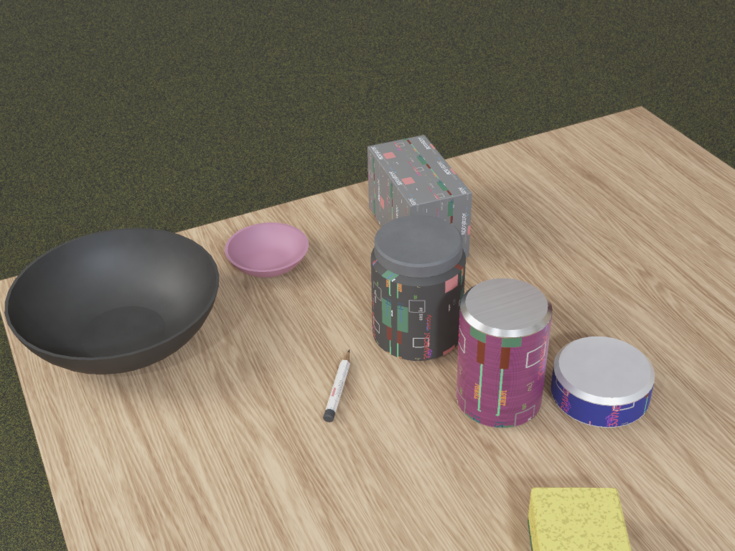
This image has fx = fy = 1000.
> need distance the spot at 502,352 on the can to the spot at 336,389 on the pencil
My estimate is 16.4 centimetres.
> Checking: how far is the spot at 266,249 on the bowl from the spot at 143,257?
approx 13 centimetres
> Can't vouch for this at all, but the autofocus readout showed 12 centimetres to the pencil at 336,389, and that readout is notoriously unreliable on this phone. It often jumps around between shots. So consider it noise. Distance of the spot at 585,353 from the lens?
Estimated at 86.5 centimetres.
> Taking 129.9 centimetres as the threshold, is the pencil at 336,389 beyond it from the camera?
No.
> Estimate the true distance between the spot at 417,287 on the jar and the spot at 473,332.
That's roughly 8.2 centimetres.
